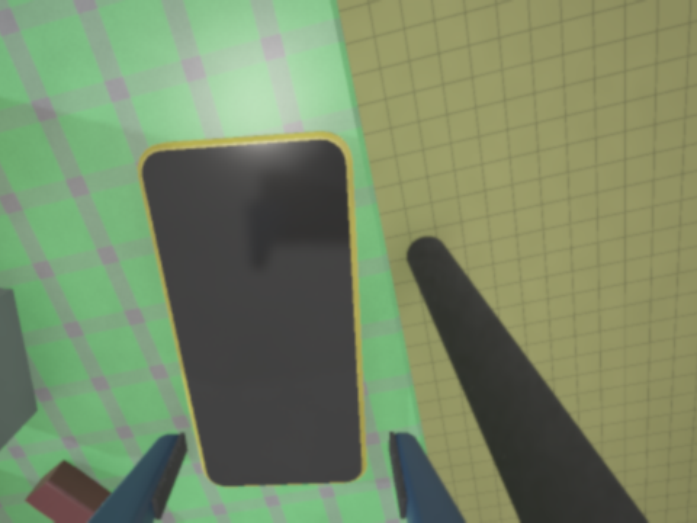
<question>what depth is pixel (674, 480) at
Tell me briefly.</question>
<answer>That's 1229 millimeters.</answer>
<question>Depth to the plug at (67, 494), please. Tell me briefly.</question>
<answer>About 175 millimeters.</answer>
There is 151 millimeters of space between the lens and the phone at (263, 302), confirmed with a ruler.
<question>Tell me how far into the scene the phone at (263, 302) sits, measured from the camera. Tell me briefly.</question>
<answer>The depth is 151 millimeters.</answer>
